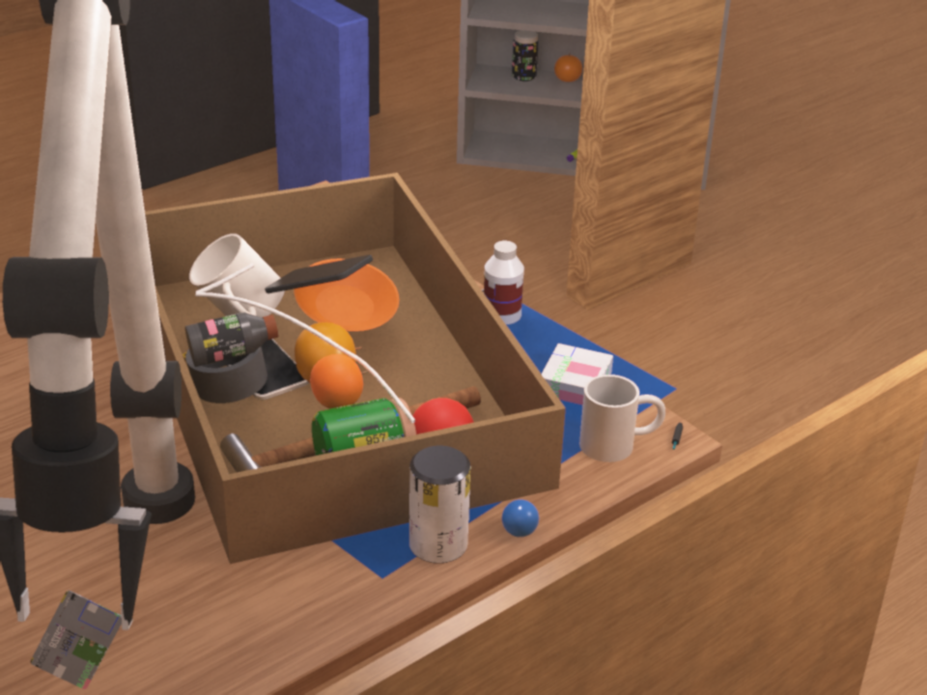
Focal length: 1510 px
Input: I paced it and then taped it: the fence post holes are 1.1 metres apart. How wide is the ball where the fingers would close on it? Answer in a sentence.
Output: I'd put it at 0.04 metres.
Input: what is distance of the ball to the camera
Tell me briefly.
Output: 1.7 metres, roughly.
